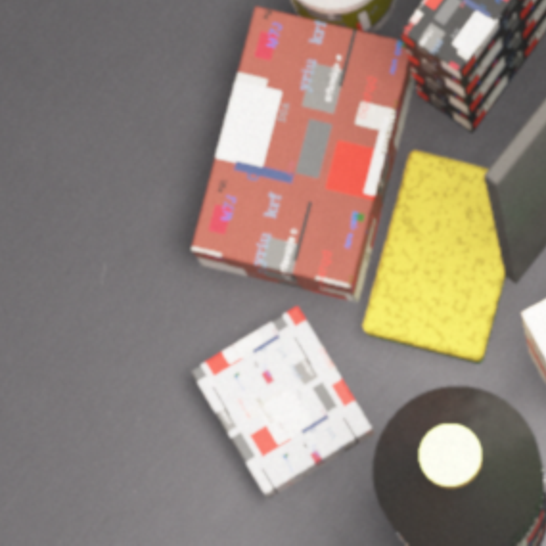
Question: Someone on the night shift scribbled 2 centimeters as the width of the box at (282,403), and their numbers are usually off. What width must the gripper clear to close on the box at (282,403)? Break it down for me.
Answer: Distance from the camera ~ 224.5 cm
Edges: (230, 434), (335, 370)
Apparent size = sqrt((335 - 230)**2 + (434 - 370)**2) = 123 px
Focal length ~ 3920 px
Physical size = distance from the camera * apparent size / focal length = 224.5 * 123 / 3920 = 7.0 cm
